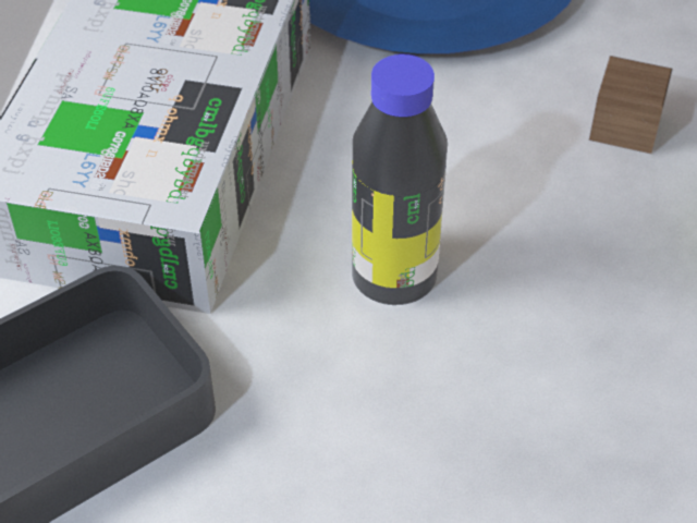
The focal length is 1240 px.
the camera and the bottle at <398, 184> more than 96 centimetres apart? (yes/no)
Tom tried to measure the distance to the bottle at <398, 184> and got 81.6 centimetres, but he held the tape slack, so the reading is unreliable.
no
